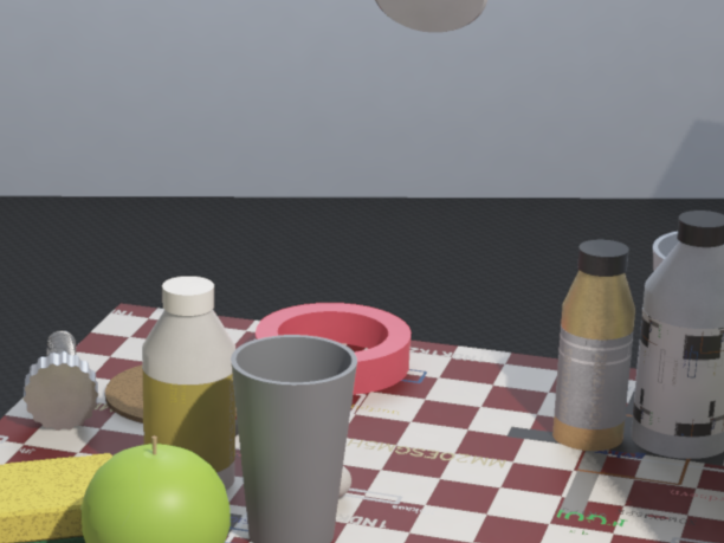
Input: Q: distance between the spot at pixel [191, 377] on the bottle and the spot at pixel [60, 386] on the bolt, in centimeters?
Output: 14 cm.
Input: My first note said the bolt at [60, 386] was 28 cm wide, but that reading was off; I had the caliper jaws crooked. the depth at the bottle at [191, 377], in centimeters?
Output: 124 cm.
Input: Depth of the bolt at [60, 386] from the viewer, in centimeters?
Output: 136 cm.
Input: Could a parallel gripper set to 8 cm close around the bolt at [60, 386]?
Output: Yes.
